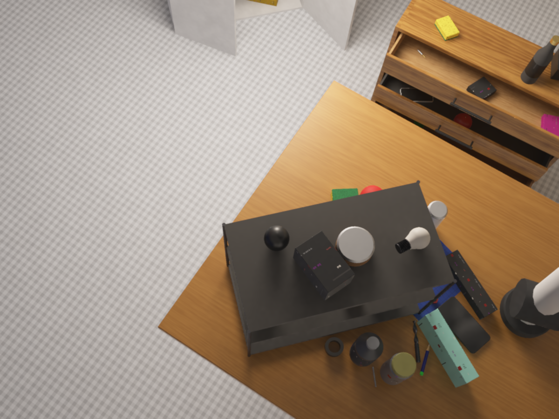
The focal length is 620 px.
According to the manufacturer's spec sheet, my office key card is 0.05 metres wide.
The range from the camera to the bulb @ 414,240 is 1.38 metres.
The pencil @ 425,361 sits 1.62 metres from the camera.
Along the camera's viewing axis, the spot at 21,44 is 3.04 metres out.
